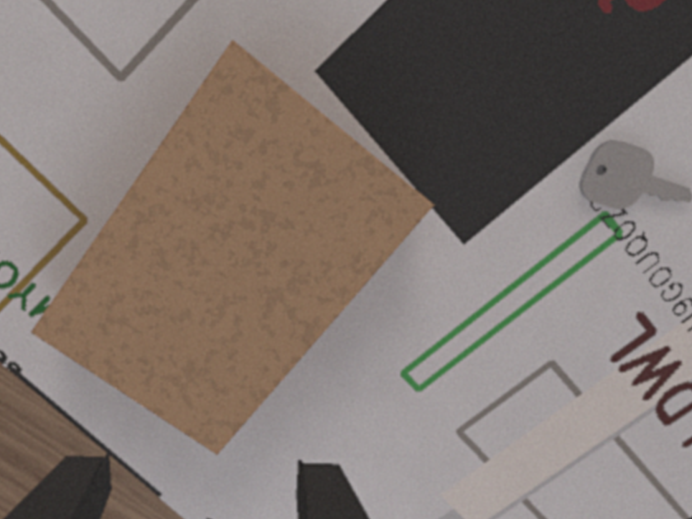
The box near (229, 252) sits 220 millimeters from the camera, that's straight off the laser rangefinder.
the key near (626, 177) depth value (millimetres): 258
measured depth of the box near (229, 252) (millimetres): 220
